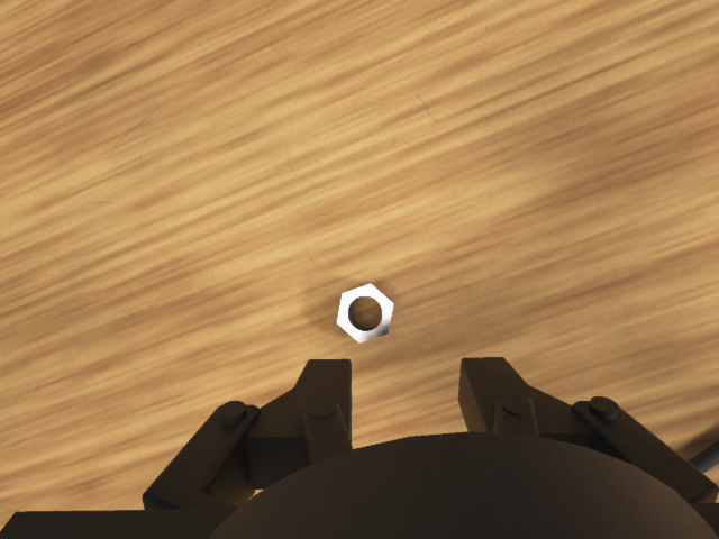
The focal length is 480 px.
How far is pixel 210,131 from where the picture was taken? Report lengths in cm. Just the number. 16.4
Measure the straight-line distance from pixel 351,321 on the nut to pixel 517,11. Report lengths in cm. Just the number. 10.8
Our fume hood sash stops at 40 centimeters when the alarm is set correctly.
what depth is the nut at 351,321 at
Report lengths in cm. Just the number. 15
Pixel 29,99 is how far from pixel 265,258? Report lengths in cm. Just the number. 10.6
